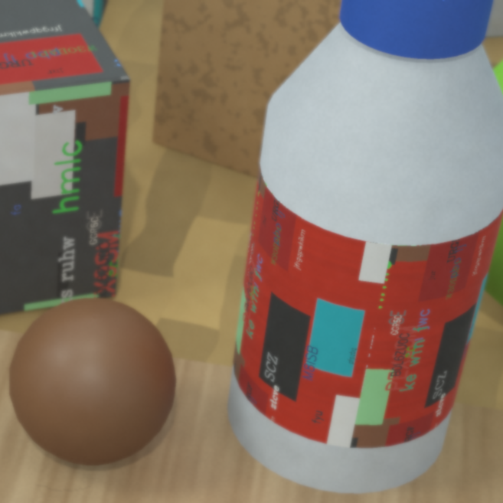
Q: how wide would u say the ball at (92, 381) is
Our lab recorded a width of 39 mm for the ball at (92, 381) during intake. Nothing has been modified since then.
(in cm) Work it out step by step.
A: True size: about 3.9 cm (as stated)
Answer: 3.9 cm
